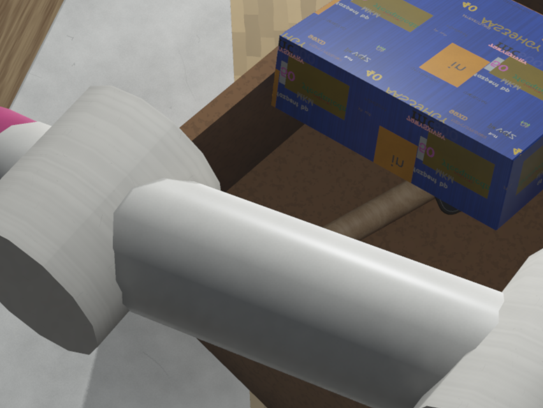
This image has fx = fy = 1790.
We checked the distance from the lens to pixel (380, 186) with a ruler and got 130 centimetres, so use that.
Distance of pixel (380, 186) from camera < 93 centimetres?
No
